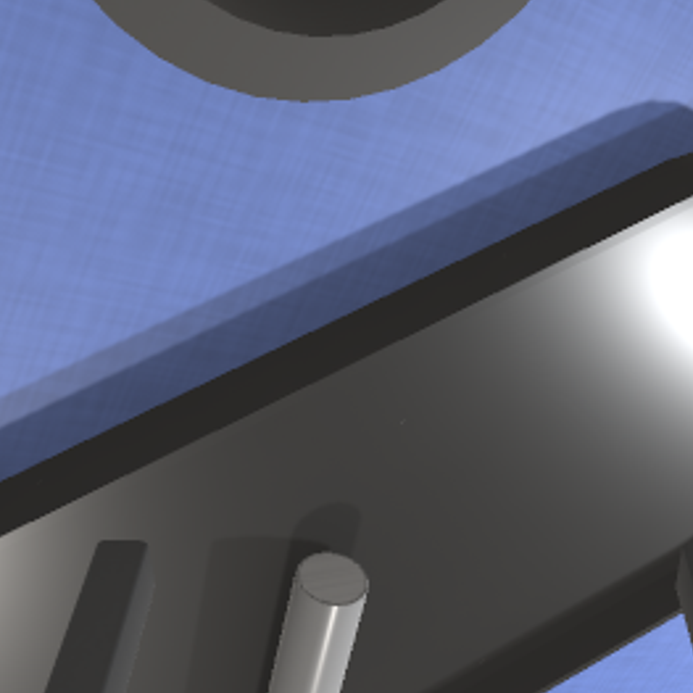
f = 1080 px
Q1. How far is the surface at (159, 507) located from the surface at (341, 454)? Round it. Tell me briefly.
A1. Around 4 centimeters, point to point.

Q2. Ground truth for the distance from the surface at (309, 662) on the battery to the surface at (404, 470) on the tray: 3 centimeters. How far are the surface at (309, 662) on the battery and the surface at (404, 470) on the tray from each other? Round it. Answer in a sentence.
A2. It comes to 3 centimeters.

